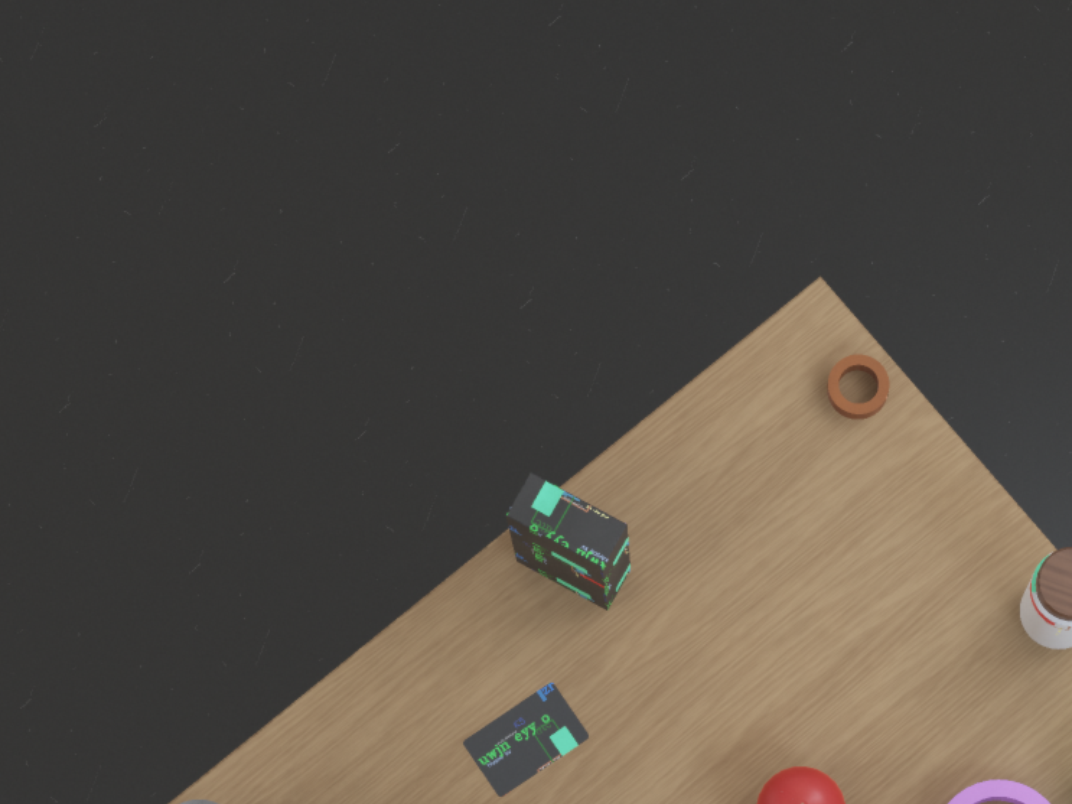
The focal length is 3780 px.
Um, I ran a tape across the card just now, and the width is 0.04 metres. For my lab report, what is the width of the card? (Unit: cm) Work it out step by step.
True size ≈ 4.0 cm (your figure)
No estimate is needed, so the answer is 4.0 cm.
